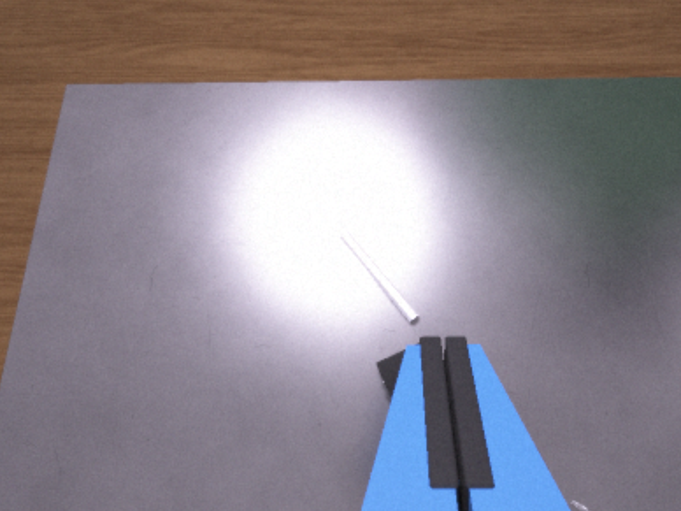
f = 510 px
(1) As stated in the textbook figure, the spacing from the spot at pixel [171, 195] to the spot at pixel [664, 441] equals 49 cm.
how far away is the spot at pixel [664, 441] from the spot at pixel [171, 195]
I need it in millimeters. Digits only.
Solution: 490
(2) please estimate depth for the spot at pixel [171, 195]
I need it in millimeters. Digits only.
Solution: 513
